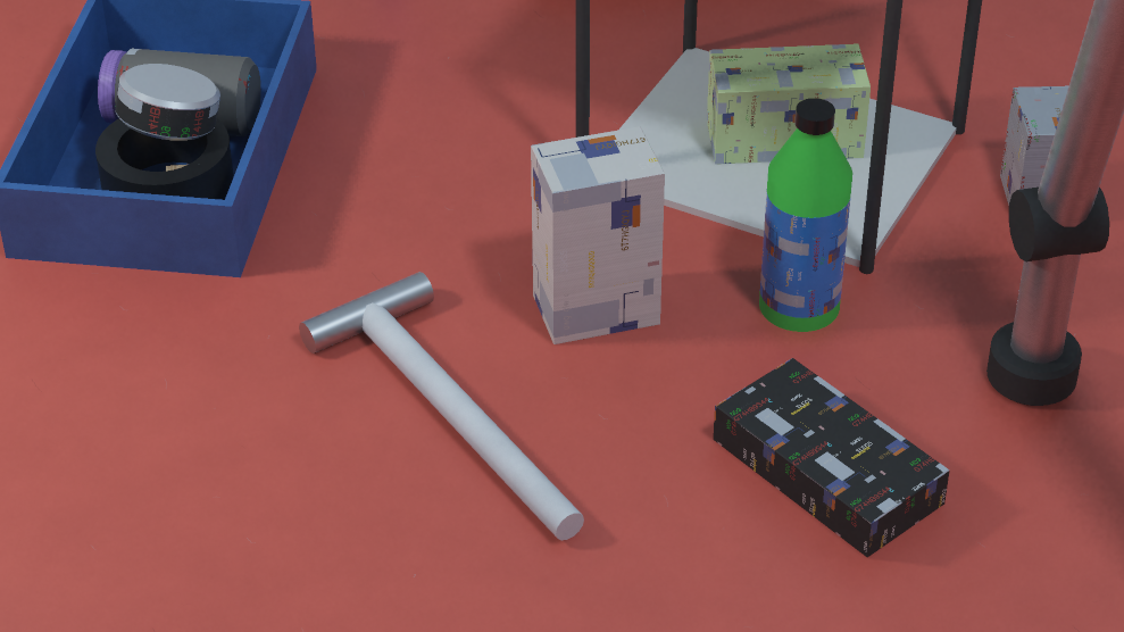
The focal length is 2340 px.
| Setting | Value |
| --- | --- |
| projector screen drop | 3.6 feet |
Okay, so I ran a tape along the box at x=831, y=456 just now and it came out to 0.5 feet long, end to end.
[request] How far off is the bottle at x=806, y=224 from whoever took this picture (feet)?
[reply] 5.4 feet.
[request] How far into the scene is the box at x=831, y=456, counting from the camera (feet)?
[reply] 5.1 feet.
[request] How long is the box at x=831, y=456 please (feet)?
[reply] 0.5 feet.
